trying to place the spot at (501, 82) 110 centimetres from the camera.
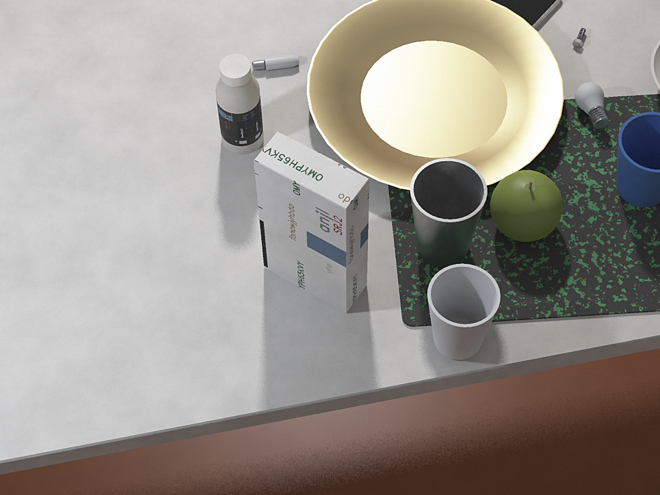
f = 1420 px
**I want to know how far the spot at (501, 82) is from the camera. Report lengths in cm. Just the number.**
149

